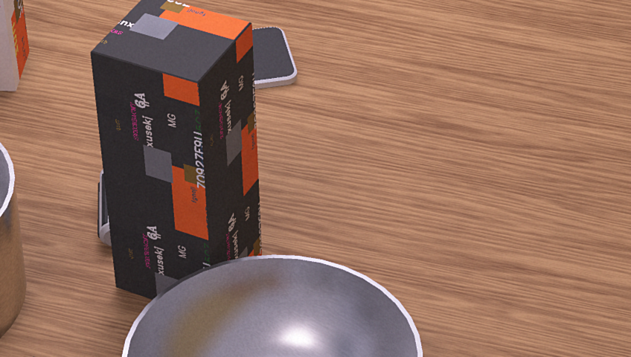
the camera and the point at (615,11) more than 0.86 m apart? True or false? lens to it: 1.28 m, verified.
true
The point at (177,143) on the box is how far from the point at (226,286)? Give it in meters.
around 0.09 m
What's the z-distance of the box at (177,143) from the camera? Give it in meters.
around 0.99 m
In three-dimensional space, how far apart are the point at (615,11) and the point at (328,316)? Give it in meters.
around 0.36 m
